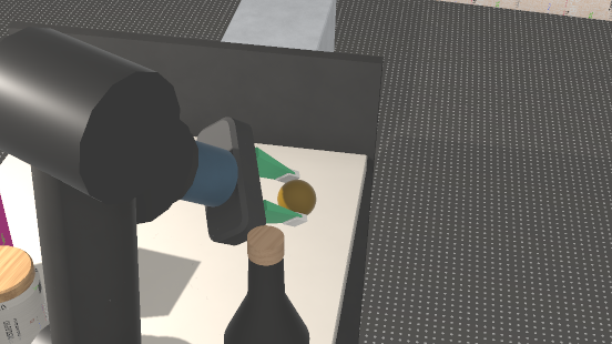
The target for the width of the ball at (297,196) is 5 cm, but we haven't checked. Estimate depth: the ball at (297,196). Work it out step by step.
Actual span ~ 3.9 cm
Edges: (280, 190), (315, 200)
Apparent span = sqrt((315 - 280)**2 + (200 - 190)**2) = 36 px
Focal length ~ 870 px
Distance = focal length * actual span / apparent span = 870 * 3.9 / 36 = 94.2 cm
